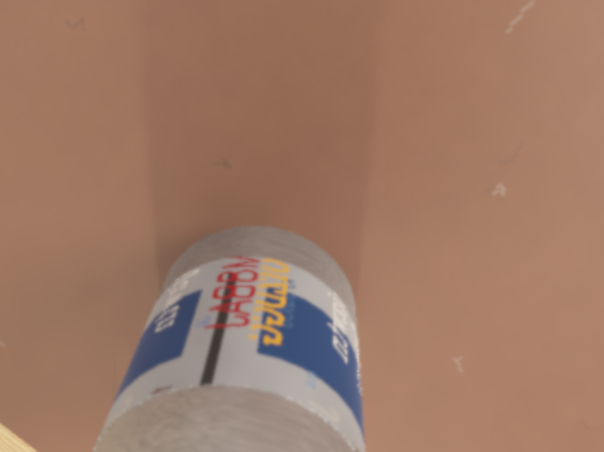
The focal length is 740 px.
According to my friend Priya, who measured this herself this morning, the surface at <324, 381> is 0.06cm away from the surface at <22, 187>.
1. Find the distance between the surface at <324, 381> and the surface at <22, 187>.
I think there's been a mix-up: it looks like 7.9cm, not 0.06cm.
